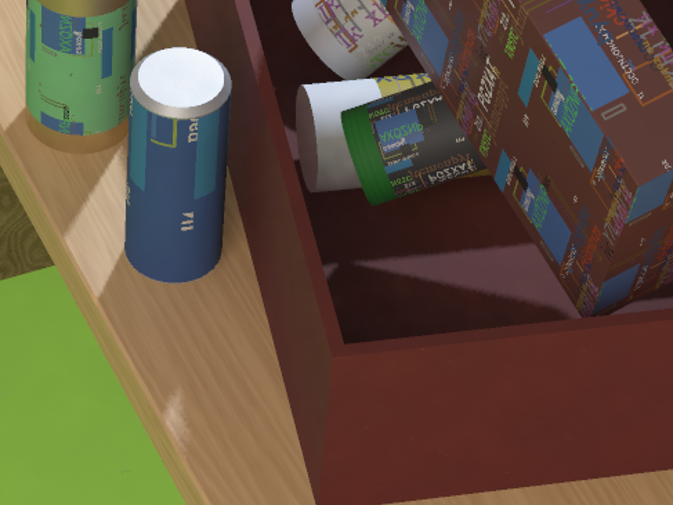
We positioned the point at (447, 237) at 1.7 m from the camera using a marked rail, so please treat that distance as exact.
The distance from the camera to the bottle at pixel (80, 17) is 1.7 m.
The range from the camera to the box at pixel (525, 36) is 1.5 m.
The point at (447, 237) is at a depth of 1.7 m.
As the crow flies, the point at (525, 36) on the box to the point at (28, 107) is 0.3 m.
